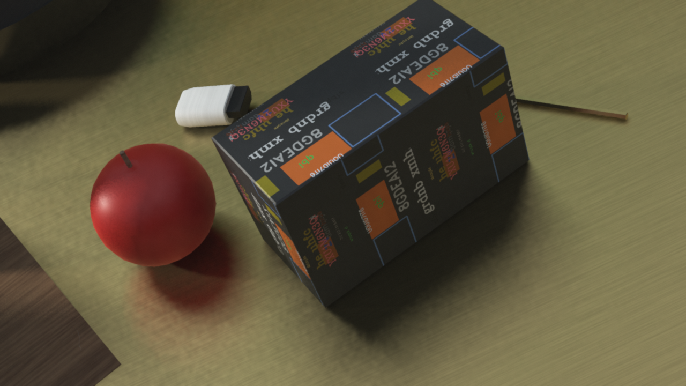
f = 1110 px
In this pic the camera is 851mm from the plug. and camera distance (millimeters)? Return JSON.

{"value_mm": 851}

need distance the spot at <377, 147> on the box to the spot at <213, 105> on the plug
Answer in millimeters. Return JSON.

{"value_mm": 229}

